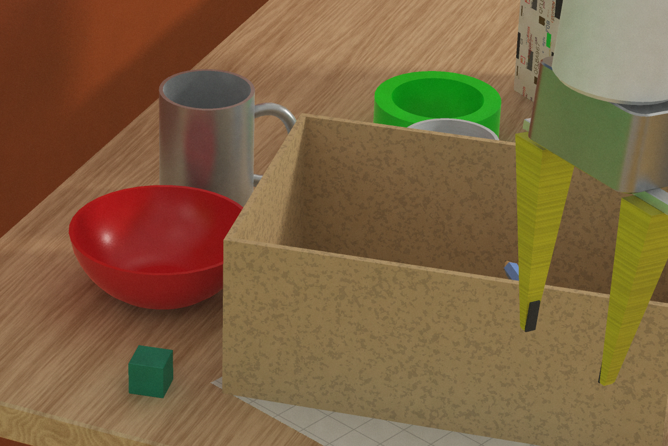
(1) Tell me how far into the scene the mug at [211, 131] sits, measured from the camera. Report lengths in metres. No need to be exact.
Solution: Around 1.7 m
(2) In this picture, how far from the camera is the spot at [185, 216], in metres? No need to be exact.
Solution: Around 1.7 m
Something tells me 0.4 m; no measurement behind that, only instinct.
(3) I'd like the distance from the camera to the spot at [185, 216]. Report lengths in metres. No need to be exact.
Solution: Around 1.7 m
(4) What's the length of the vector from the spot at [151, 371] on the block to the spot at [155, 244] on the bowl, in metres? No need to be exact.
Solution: Around 0.2 m
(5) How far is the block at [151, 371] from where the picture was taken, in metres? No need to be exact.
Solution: Around 1.6 m
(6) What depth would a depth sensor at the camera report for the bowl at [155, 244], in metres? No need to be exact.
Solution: Around 1.7 m
